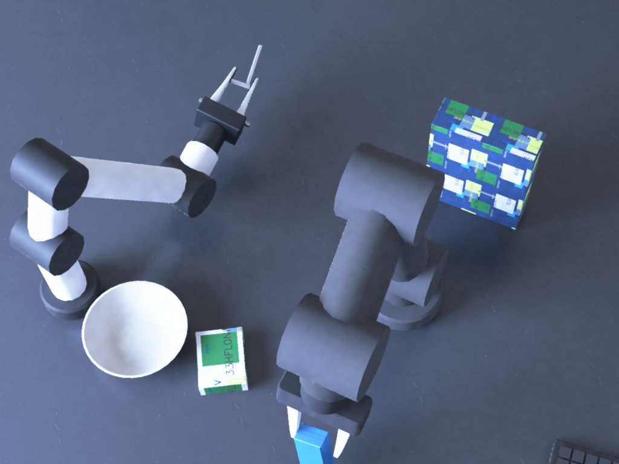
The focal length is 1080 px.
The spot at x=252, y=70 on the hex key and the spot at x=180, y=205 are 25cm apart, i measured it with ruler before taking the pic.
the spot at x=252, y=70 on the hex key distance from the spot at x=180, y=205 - 25cm
